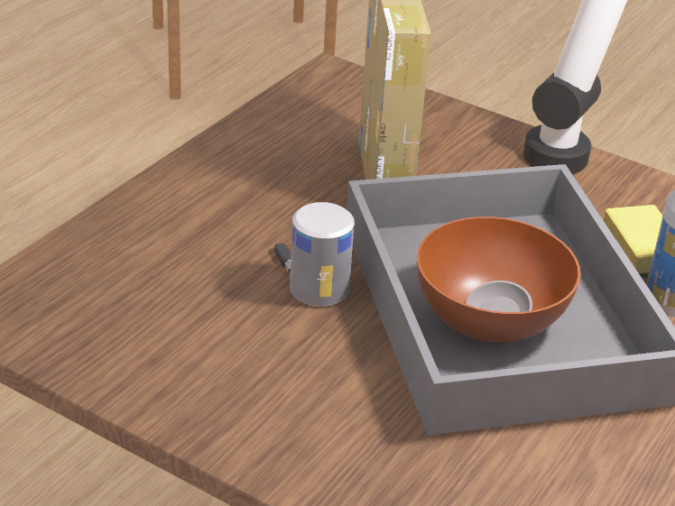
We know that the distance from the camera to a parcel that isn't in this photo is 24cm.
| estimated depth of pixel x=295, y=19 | 359cm |
